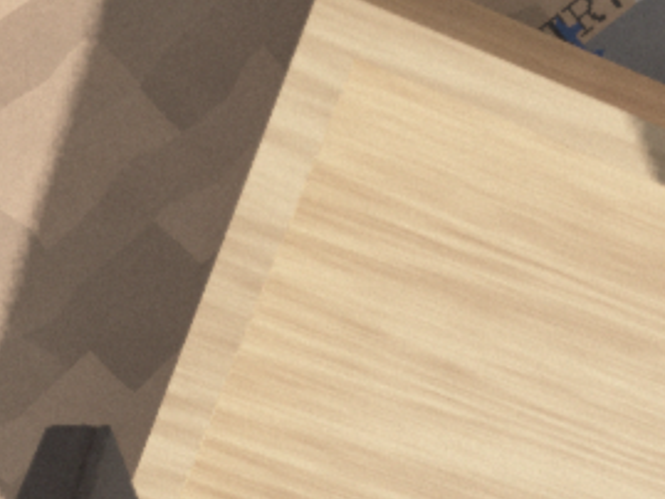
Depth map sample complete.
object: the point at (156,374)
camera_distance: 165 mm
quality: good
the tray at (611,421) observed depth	156 mm.
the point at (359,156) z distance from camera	143 mm.
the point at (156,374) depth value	165 mm.
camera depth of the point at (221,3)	140 mm.
